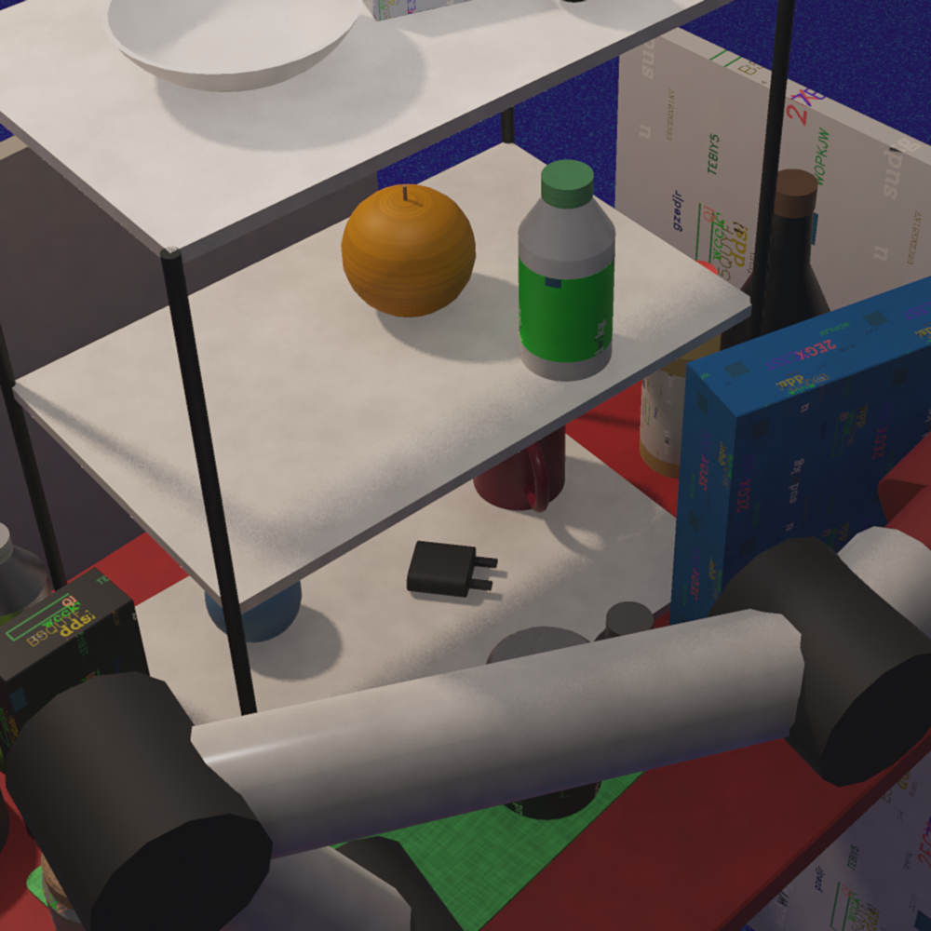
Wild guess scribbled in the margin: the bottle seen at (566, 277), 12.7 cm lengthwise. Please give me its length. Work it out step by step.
Distance ≈ 109.5 cm
Opposite edges: (566, 160), (566, 381)
Size in pixels = 381 − 160 = 221 px
Focal length ≈ 1870 px
Physical size = distance × size in pixels / focal length = 109.5 × 221 / 1870 = 12.9 cm
